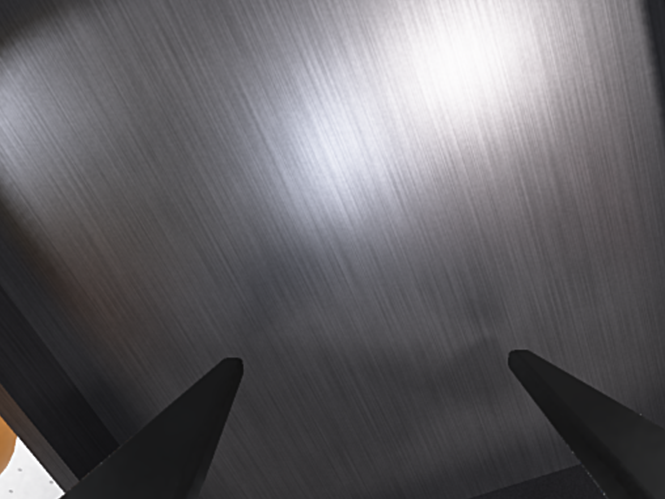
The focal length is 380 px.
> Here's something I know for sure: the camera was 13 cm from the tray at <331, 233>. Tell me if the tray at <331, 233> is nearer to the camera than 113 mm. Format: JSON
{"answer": false}
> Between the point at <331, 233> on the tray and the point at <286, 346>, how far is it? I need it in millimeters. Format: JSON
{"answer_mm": 48}
